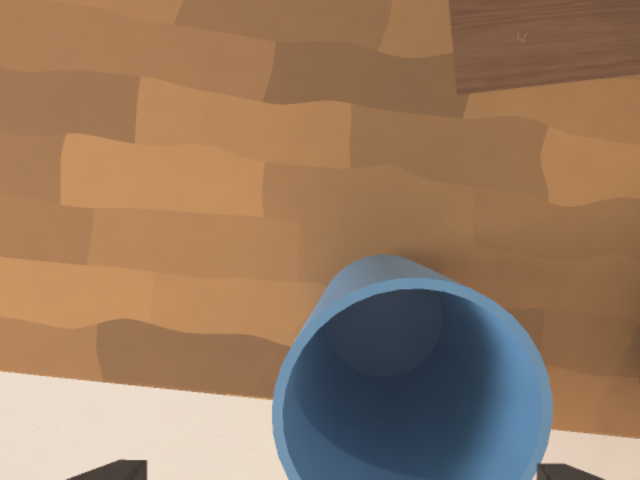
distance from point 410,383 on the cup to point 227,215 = 10.2 cm
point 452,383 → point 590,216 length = 9.4 cm
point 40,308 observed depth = 31.6 cm
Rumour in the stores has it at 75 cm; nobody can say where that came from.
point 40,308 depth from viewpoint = 31.6 cm
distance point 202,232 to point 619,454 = 108.9 cm
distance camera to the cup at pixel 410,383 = 30.4 cm
